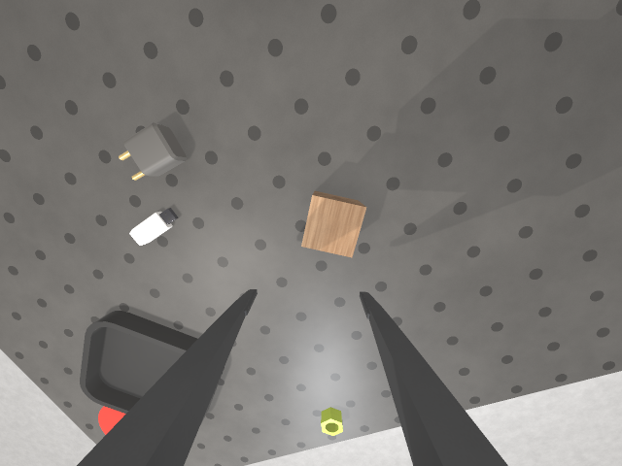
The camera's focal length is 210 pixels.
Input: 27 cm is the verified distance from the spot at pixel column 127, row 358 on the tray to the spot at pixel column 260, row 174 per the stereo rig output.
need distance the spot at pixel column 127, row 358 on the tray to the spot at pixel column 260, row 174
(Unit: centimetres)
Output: 27 cm
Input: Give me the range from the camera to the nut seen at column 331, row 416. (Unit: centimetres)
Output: Approximately 24.1 cm
